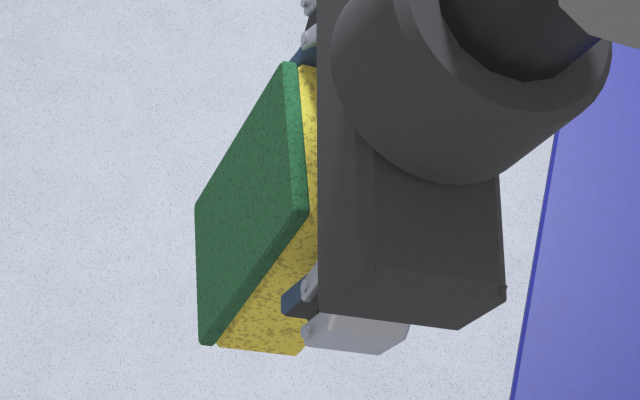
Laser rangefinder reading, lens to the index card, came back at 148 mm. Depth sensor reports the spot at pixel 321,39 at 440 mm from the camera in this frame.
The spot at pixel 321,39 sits 440 mm from the camera.
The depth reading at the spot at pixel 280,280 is 485 mm.
